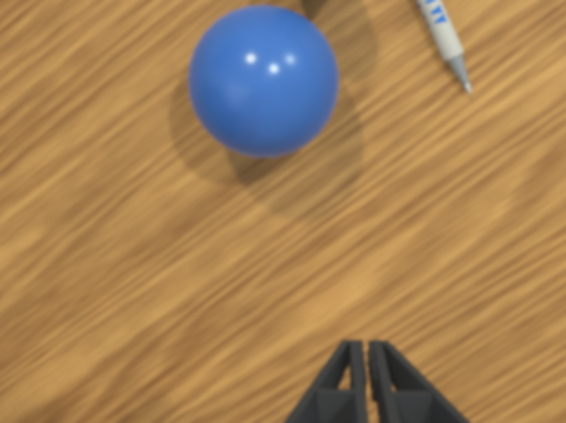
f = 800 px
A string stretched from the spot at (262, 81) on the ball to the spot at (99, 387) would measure 0.206 m.
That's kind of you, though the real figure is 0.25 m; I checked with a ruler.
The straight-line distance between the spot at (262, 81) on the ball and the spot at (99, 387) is 0.25 m.
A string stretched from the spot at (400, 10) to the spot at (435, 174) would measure 0.098 m.
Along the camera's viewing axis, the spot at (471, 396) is 0.503 m out.
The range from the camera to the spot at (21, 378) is 0.529 m.
